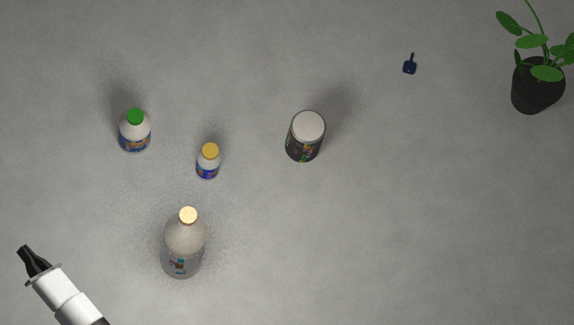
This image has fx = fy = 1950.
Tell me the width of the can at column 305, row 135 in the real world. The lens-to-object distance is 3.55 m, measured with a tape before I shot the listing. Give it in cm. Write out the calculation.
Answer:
Depth = 355.0 cm (from the question)
Edges: (288, 130), (321, 141)
Size in the image = √((321 - 288)² + (141 - 130)²) = 35 px
True size = depth × size in the image / focal length = 355.0 × 35 / 1950 = 6.4 cm
